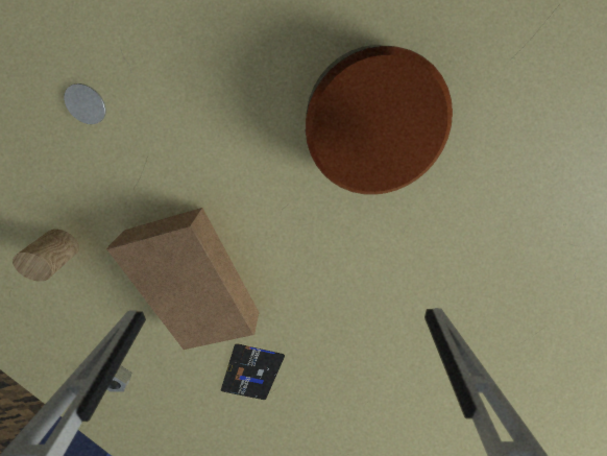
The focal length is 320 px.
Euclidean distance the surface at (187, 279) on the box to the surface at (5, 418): 107in
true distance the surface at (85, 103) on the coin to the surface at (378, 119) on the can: 7.5in
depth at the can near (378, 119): 7in
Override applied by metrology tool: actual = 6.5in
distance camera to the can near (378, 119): 6.5in
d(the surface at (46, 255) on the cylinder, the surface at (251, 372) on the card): 8.2in
